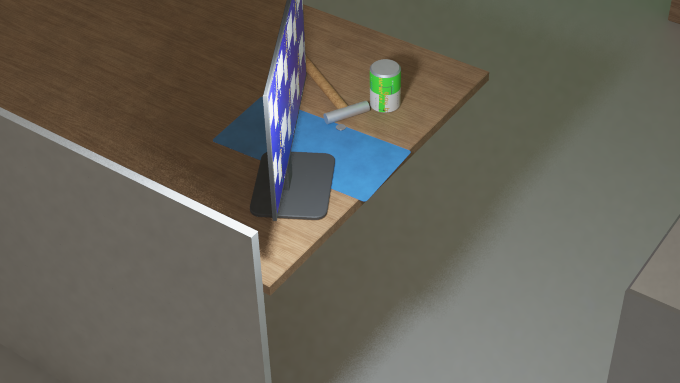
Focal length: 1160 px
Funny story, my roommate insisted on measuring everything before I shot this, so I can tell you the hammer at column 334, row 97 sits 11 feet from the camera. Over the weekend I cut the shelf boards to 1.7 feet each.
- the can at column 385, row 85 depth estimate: 11 feet
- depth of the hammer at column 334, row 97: 11 feet
